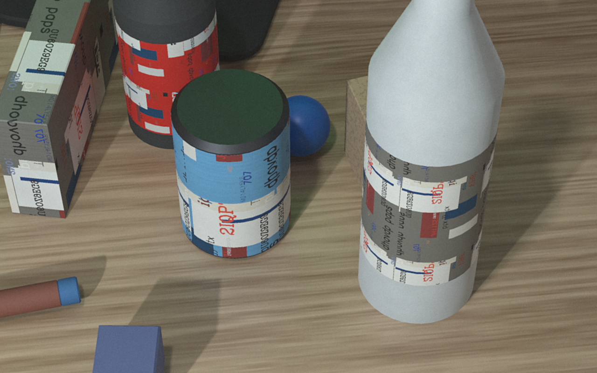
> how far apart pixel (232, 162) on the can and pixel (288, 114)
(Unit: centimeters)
4.8cm
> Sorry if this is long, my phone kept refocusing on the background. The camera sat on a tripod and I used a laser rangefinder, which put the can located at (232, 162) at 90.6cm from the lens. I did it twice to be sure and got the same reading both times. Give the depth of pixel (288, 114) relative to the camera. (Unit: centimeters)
92.3cm
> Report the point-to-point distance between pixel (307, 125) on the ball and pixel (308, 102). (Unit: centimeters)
1.9cm
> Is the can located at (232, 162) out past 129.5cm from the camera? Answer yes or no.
no
